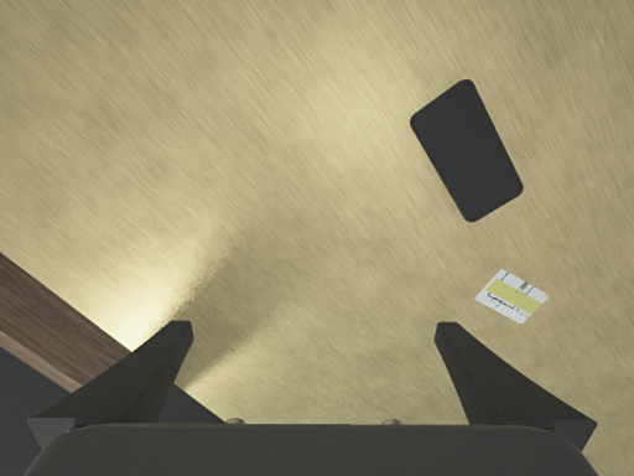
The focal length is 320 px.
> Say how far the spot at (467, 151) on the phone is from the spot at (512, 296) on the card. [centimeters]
Approximately 21.5 centimeters.
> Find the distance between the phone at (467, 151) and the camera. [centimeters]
Approximately 34.5 centimeters.
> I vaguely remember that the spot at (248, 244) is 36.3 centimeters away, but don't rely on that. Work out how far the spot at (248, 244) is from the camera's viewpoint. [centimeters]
Approximately 39.9 centimeters.
